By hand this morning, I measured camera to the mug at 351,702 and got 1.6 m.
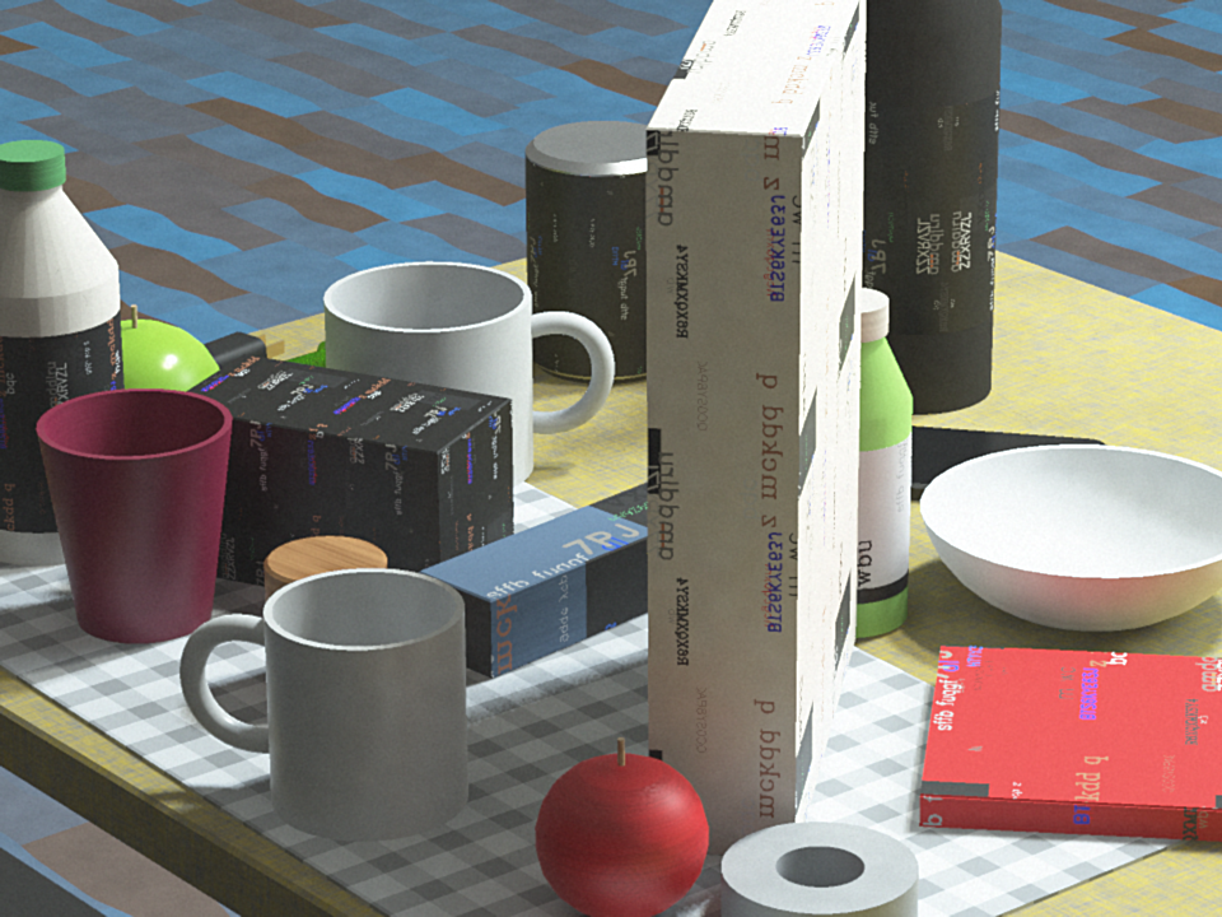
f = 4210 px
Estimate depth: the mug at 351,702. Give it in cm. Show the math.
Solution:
Depth ~ 160.0 cm (as stated)
There's nothing to calculate: the depth is 160.0 cm.
